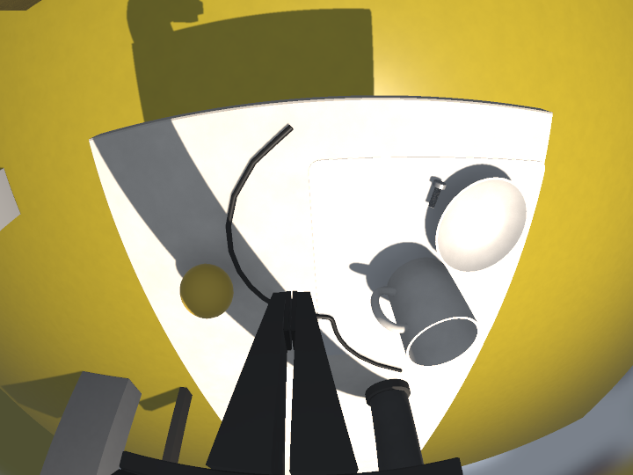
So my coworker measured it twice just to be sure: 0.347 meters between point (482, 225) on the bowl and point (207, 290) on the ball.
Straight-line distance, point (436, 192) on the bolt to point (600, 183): 1.456 meters.
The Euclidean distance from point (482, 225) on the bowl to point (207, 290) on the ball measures 0.347 meters.
